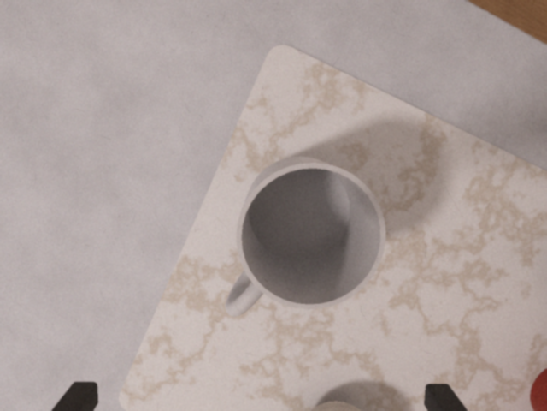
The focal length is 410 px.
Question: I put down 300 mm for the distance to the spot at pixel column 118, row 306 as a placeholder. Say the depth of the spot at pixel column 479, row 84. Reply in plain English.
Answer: Close to 312 mm.

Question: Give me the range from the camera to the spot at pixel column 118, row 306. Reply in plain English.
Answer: Around 336 mm.

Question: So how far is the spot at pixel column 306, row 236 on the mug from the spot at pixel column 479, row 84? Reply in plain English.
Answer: I'd say 176 mm.

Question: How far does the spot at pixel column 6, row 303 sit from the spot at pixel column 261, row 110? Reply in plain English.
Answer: Looks like 261 mm.

